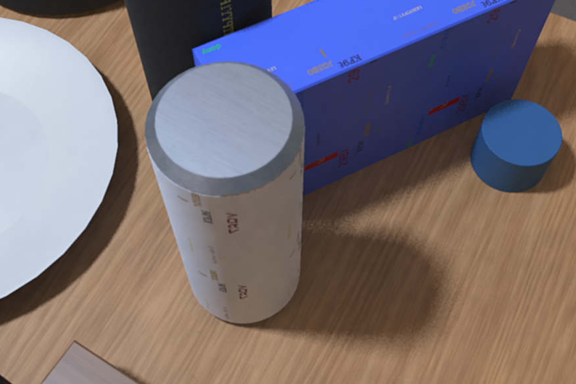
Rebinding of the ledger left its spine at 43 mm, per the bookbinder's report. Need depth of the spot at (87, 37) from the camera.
432 mm or so.
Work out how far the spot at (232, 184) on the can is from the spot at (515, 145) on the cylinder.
Roughly 183 mm in a straight line.
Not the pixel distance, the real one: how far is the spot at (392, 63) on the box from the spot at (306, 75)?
Just about 40 mm.
